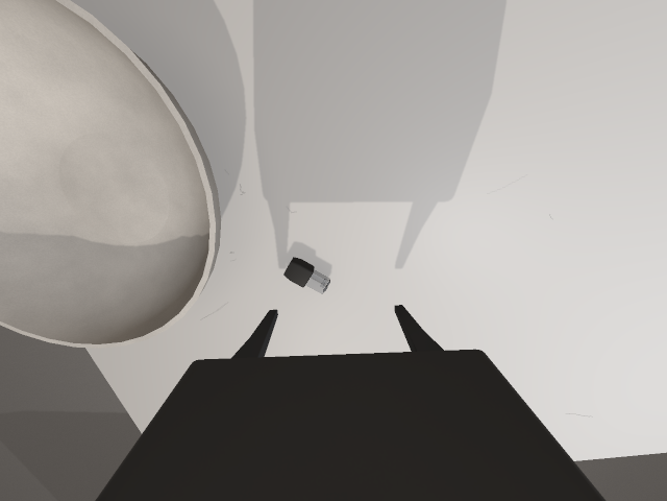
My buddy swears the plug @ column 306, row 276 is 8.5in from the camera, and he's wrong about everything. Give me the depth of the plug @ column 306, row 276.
Around 6.6in.

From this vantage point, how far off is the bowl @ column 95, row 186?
I'd say 6.2in.

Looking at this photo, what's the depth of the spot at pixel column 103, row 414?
About 54.8in from the camera.

